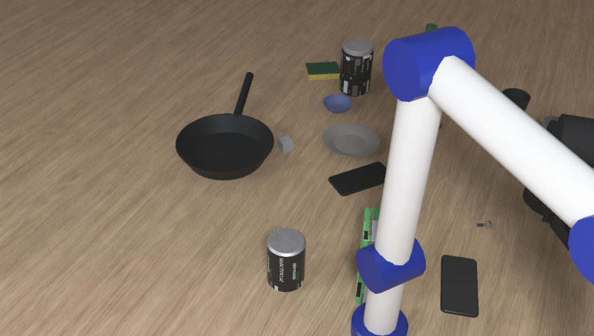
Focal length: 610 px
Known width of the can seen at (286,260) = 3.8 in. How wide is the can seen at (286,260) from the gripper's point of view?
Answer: 3.8 in
